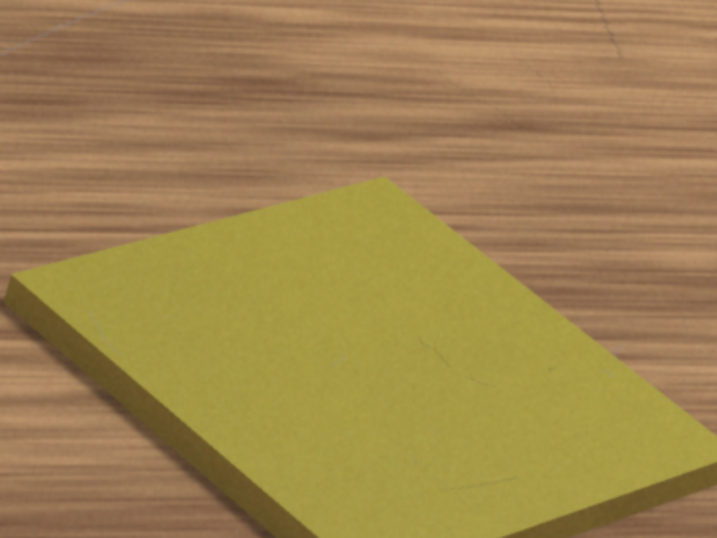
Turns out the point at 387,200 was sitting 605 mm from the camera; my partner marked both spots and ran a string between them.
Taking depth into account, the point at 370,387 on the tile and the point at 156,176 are 56 mm apart.
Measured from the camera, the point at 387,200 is 605 mm away.
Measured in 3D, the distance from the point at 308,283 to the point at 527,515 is 51 mm.
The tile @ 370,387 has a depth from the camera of 564 mm.
